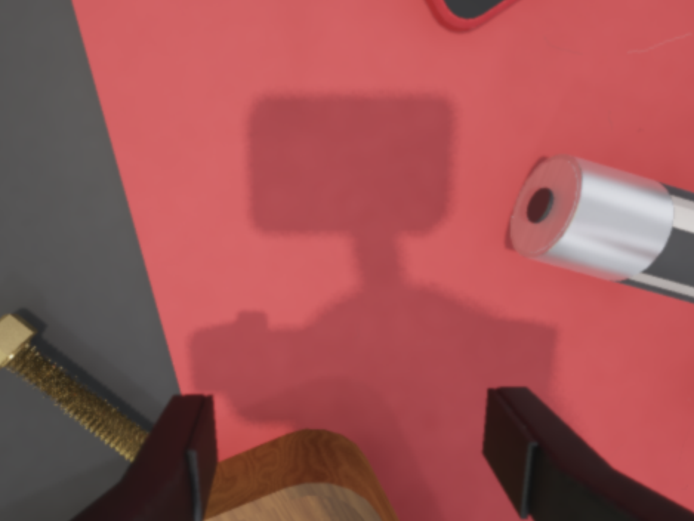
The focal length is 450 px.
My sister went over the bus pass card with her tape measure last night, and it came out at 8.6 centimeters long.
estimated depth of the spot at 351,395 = 17.7 centimeters
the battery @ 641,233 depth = 13.3 centimeters
